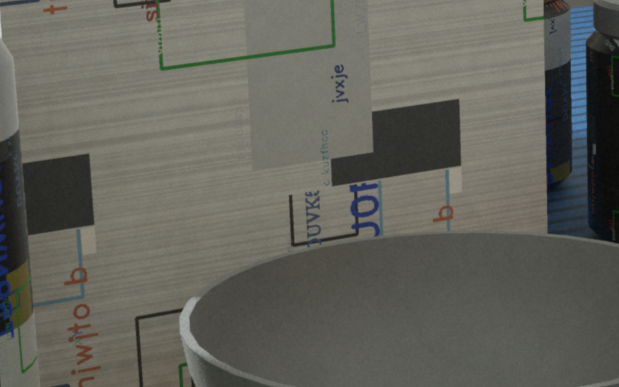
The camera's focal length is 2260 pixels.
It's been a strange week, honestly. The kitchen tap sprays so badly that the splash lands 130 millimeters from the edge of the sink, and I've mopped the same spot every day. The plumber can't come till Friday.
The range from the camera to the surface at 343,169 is 807 millimeters.
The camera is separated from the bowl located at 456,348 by 765 millimeters.
